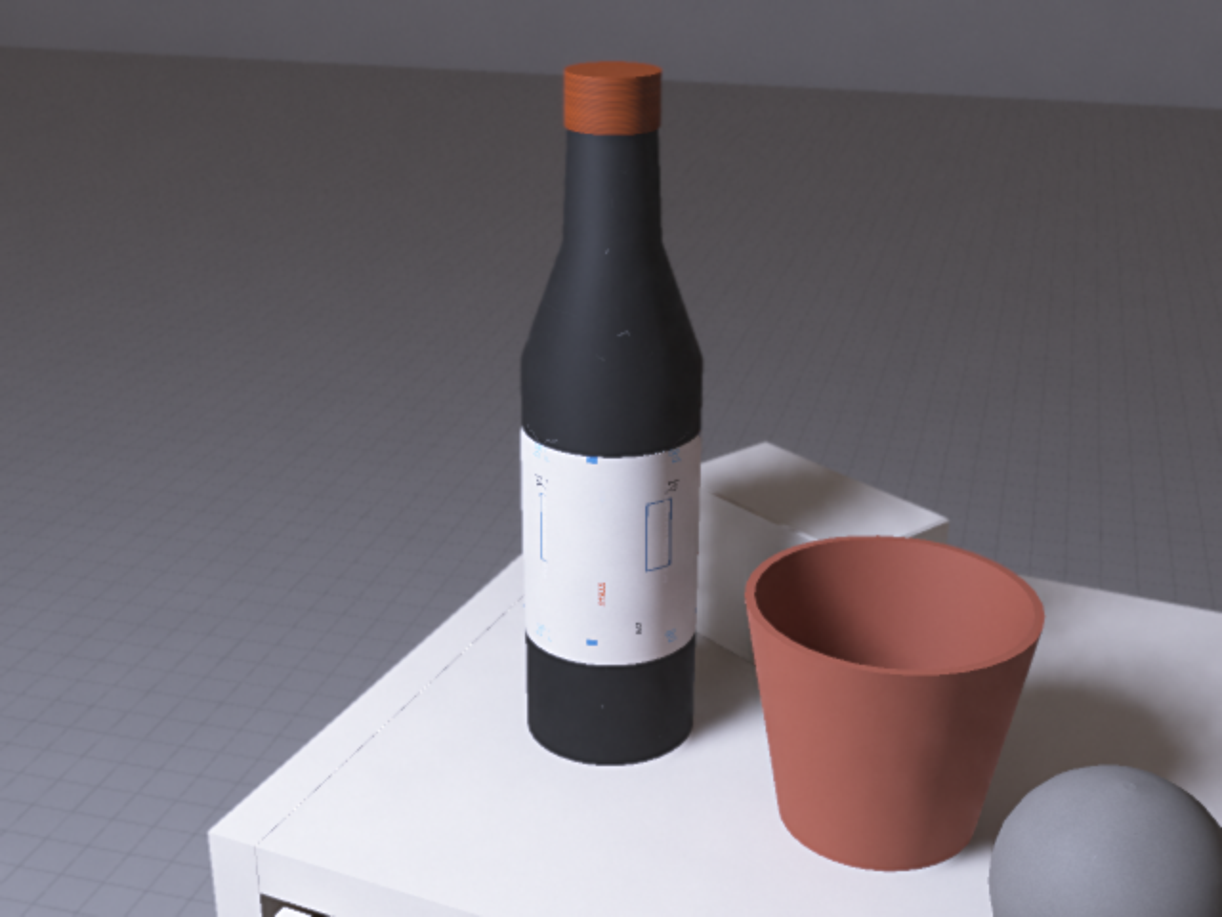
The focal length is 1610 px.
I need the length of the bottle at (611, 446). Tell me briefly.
Approximately 0.234 m.
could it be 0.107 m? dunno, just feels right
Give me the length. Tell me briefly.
It's about 0.234 m long.
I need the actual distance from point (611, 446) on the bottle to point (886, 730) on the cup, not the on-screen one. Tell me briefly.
I'd say 0.121 m.
